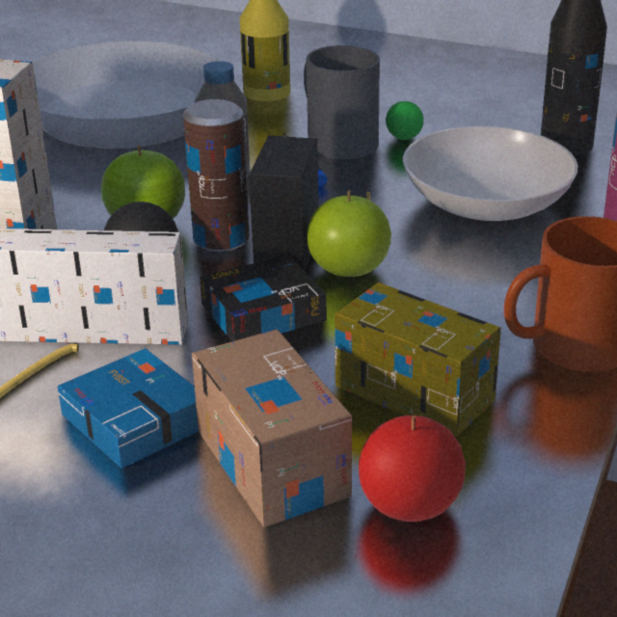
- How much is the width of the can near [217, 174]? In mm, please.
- Around 52 mm across.
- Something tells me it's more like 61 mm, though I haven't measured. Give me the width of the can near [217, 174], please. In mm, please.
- roughly 52 mm
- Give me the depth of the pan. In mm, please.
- It's about 1439 mm away.
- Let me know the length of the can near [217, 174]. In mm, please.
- Looks like 140 mm.
